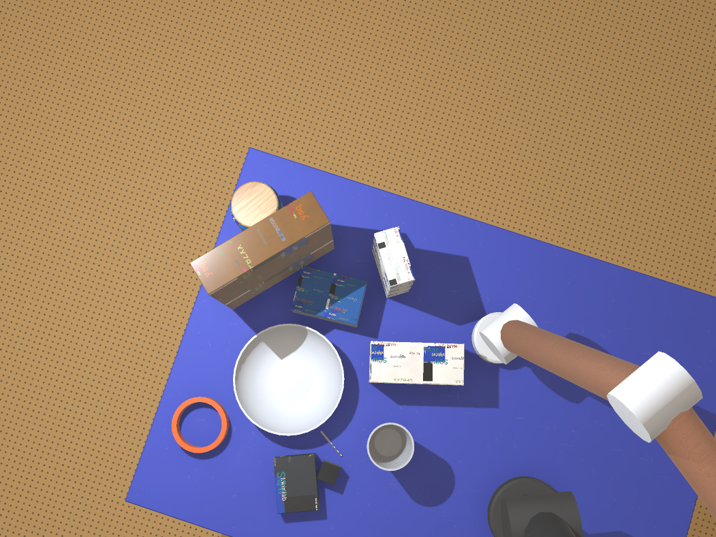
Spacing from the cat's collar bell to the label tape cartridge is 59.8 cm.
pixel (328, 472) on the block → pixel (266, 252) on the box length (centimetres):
41.5
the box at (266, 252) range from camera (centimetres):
131.6
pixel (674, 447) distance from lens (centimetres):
94.7
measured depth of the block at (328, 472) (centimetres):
150.1
